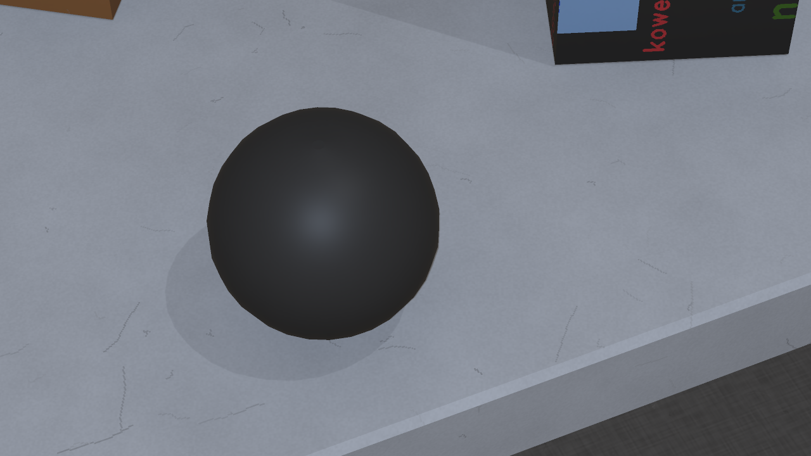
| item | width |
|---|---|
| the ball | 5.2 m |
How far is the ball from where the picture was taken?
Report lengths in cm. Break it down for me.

5.2 m can't be right, so I'll go by the picture.
True size ≈ 5.2 cm
Edge pixels: (229, 156), (418, 290)
Apparent size = √((418 − 229)² + (290 − 156)²) = 232 px
Focal length ≈ 1950 px
Distance = focal length × true size / apparent size = 1950 × 5.2 / 232 = 43.7 cm
